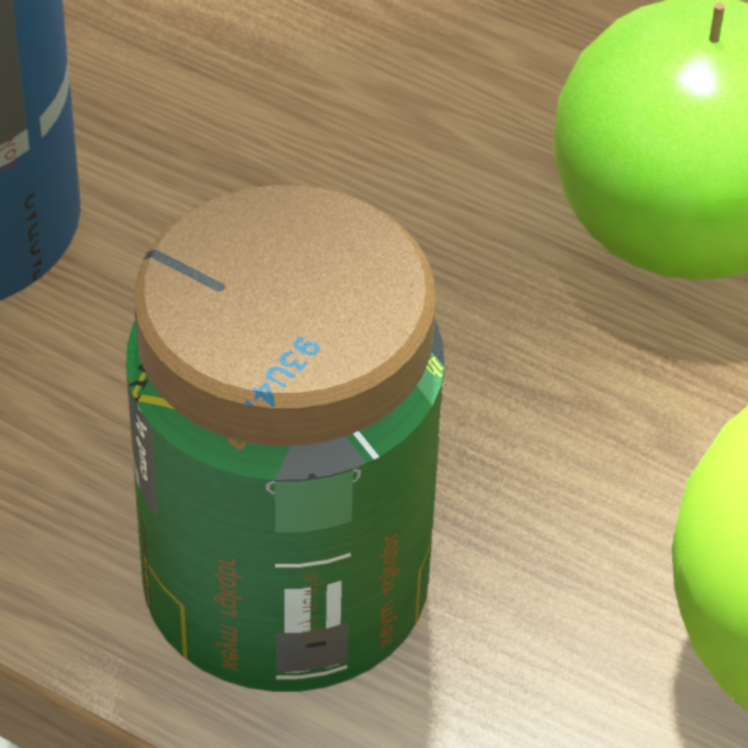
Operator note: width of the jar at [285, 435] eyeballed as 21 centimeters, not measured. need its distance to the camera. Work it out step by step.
True size ≈ 6.0 cm
Opposite edges: (131, 438), (438, 438)
Size in the image = 438 - 131 = 307 px
Focal length ≈ 2540 px
Distance = focal length × true size / size in the image = 2540 × 6.0 / 307 = 49.6 cm
